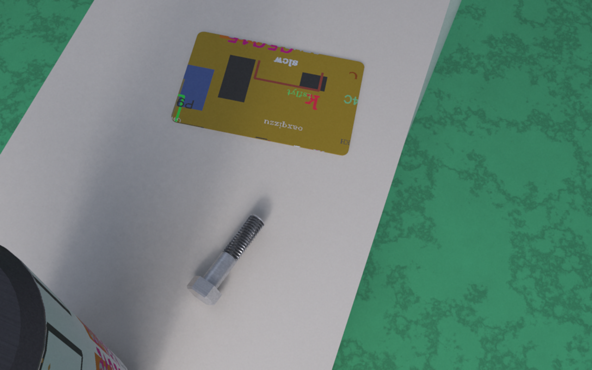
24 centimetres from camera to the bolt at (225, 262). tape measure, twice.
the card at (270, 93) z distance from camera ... 27.9 centimetres
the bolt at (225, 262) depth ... 24 centimetres
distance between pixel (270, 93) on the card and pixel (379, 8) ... 6.6 centimetres
